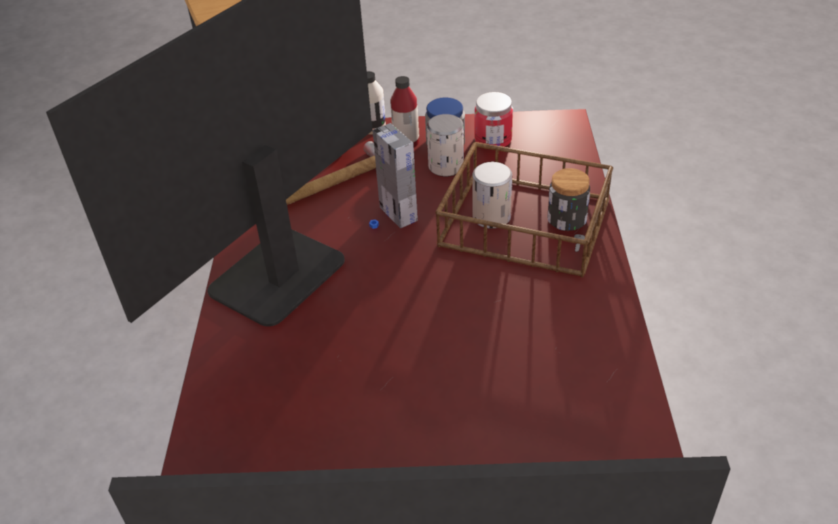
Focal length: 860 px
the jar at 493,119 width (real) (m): 0.08
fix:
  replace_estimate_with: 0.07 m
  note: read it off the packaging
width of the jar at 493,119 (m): 0.07
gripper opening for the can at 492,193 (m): 0.06
